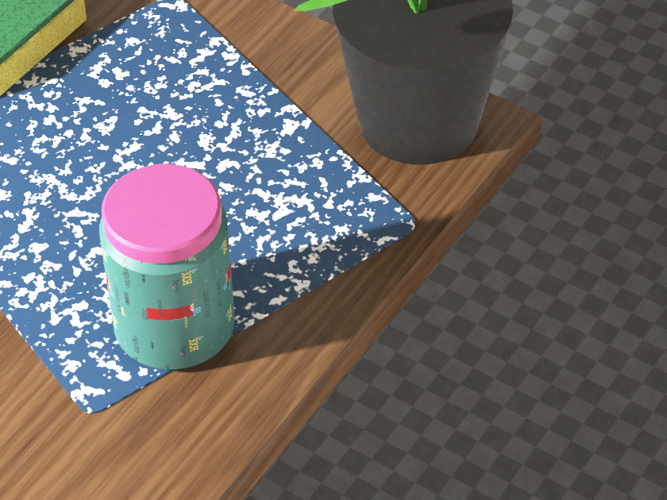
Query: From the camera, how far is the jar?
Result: Around 117 centimeters.
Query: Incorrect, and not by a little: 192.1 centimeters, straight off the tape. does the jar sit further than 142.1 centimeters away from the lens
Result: Yep.
